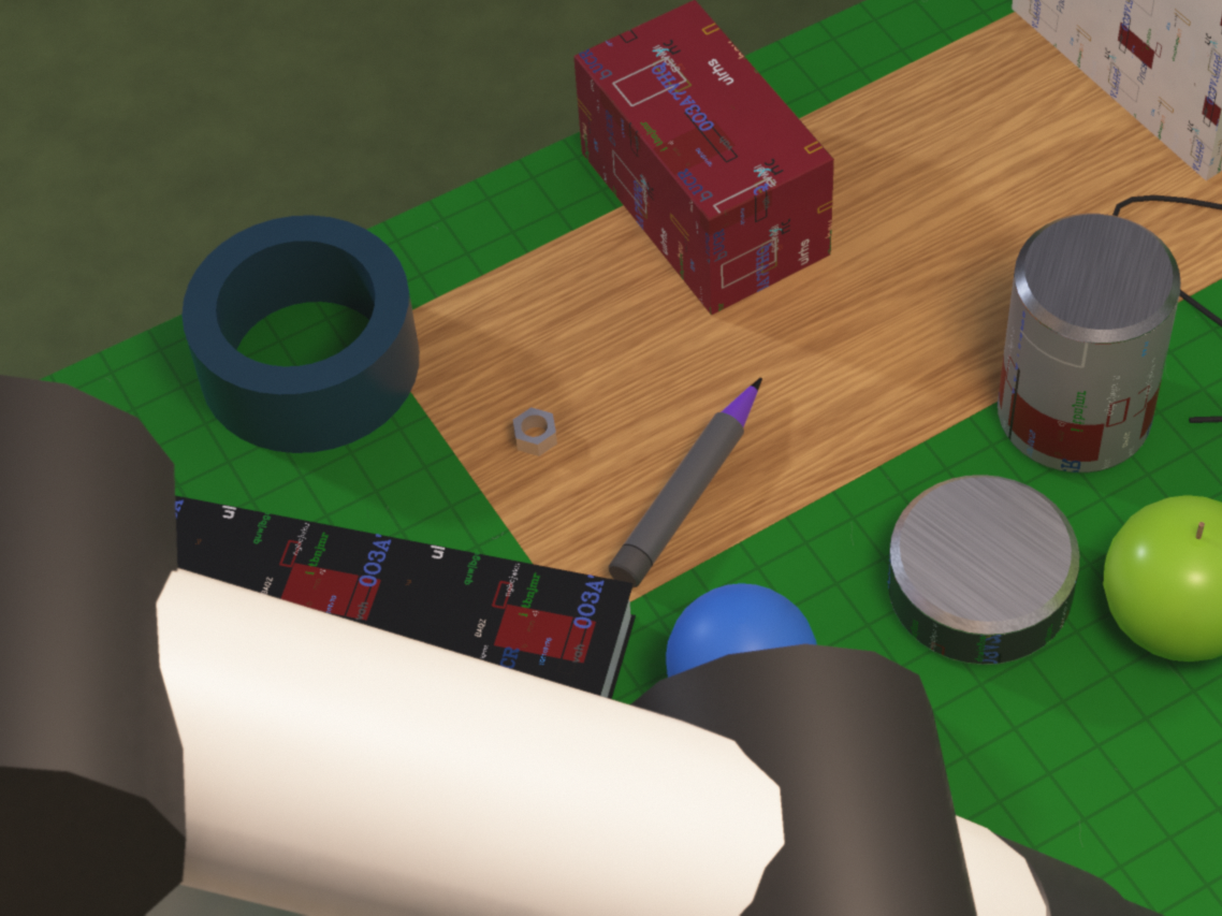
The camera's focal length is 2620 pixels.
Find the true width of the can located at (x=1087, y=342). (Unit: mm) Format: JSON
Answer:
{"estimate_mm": 72}
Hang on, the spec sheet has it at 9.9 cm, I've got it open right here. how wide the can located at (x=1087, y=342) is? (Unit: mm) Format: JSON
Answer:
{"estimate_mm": 99}
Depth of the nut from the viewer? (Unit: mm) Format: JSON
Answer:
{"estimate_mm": 1730}
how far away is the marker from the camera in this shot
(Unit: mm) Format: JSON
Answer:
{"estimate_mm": 1677}
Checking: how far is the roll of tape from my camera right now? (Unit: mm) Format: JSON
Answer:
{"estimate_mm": 1774}
